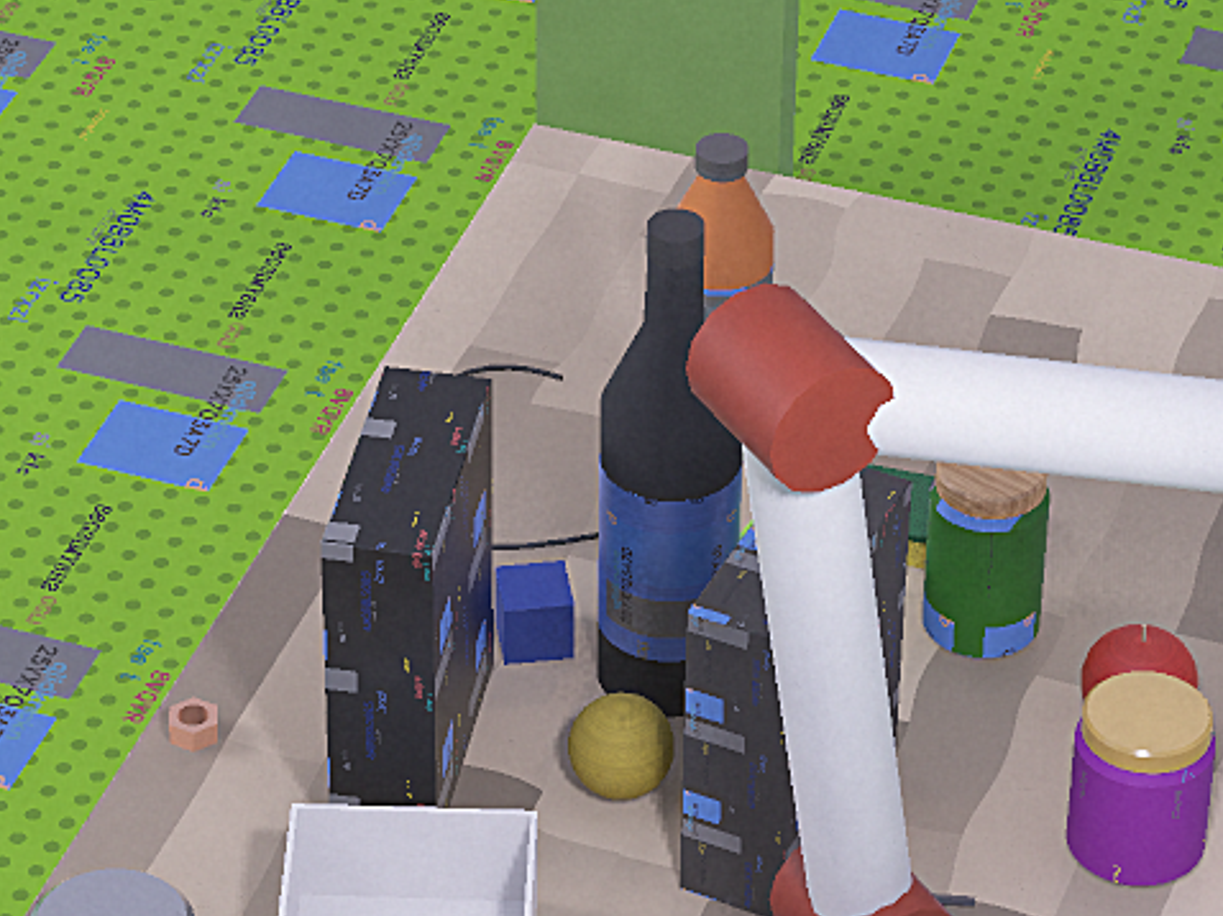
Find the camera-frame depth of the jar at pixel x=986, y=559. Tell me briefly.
Approximately 277 cm.
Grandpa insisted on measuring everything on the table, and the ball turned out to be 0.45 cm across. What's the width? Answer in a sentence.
About 6 cm, going by the photo. Is 0.45 cm a typo?
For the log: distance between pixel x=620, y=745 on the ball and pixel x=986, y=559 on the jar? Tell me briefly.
Just about 23 cm.
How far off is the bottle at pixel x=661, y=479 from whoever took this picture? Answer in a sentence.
It's about 268 cm away.
